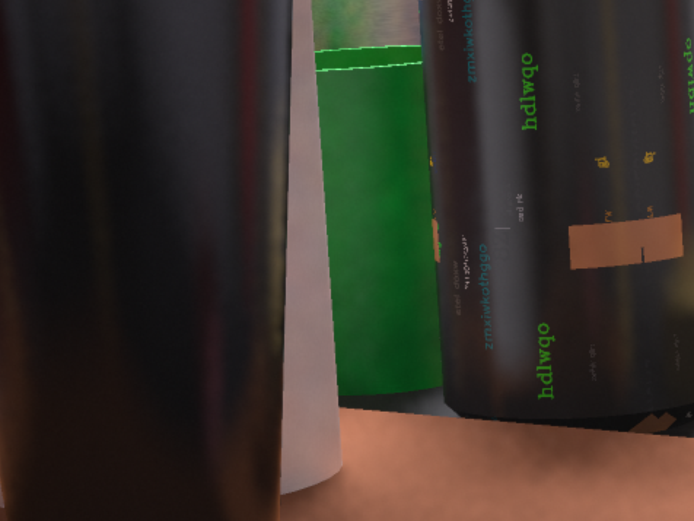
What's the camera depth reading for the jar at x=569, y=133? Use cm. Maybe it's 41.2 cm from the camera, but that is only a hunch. 71.5 cm.
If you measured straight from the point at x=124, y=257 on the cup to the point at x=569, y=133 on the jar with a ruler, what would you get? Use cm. Somewhere around 17.8 cm.
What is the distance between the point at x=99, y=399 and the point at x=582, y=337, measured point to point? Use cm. Straight line: 18 cm.
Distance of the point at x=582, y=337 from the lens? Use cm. The point at x=582, y=337 sits about 72.1 cm away.
